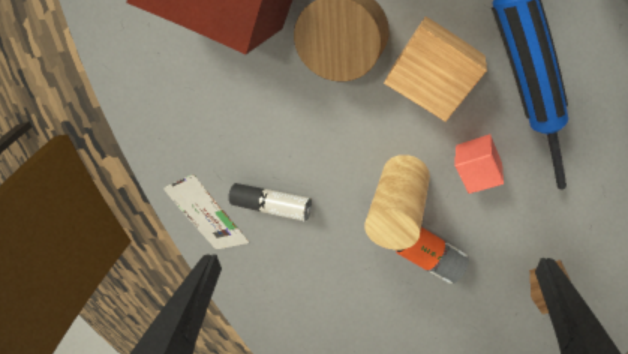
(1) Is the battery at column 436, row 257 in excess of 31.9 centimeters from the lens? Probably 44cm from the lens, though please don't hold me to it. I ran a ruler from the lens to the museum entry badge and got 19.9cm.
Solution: No.
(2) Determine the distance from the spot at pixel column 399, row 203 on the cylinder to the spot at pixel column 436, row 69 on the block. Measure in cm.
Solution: 7.5 centimeters.
